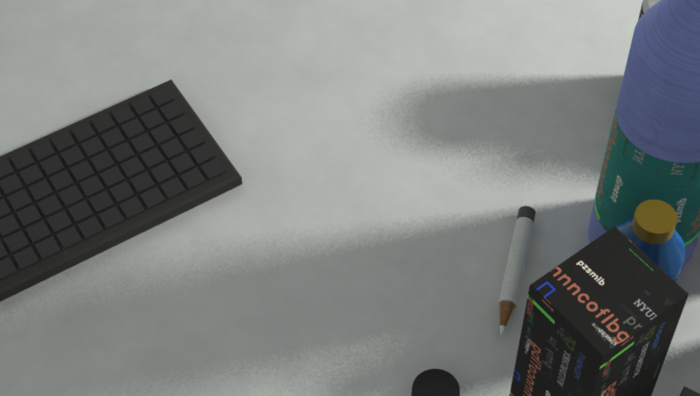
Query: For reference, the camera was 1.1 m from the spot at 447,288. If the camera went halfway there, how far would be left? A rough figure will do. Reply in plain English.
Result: It works out to 0.55 m.
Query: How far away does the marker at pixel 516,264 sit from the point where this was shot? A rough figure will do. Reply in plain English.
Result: Depth: 1.1 m.
